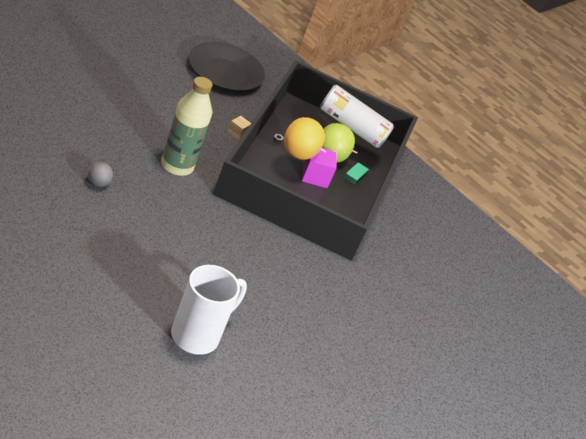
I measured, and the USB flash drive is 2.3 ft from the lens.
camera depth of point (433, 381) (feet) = 5.4
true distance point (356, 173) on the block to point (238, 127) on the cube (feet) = 0.8
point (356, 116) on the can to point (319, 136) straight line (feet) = 0.4
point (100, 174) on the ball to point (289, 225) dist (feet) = 1.1
